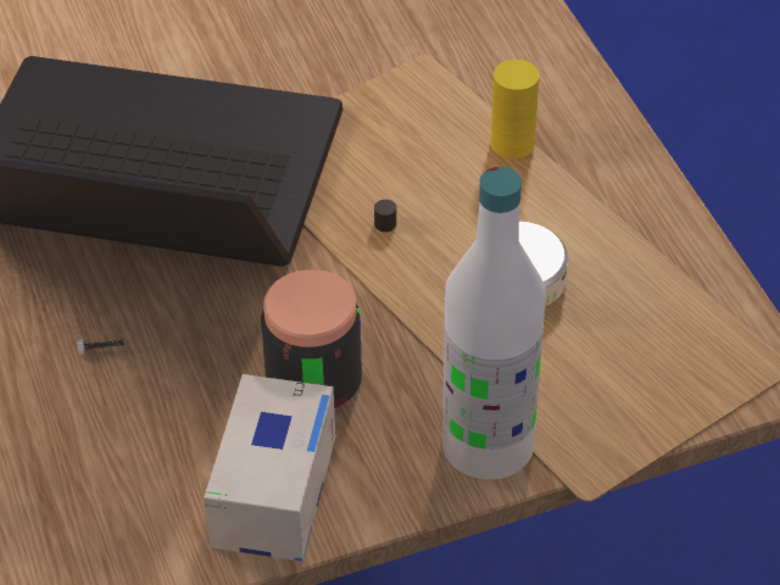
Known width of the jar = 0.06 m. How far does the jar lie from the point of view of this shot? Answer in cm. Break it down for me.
Real size ≈ 6.0 cm (your figure)
Edge pixels: (263, 340), (360, 337)
Size in the image = √((360 − 263)² + (340 − 337)²) = 97 px
Focal length ≈ 1920 px
Depth = focal length × real size / size in the image = 1920 × 6.0 / 97 = 118.8 cm
